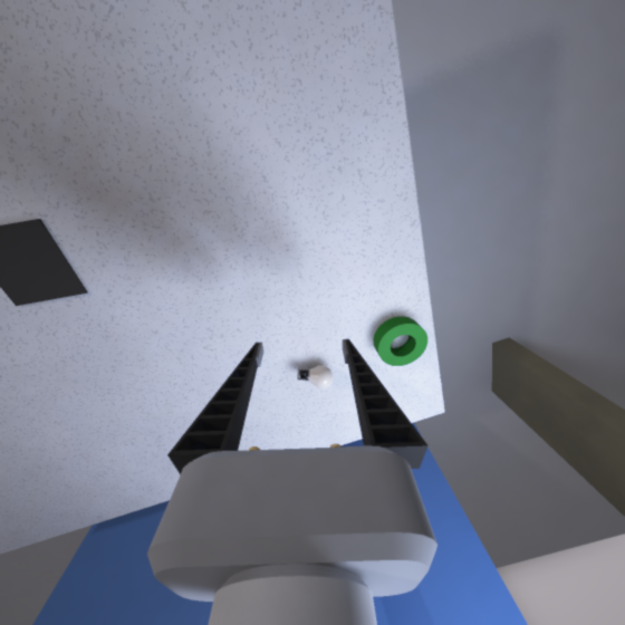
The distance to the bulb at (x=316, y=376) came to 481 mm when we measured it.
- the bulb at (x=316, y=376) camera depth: 481 mm
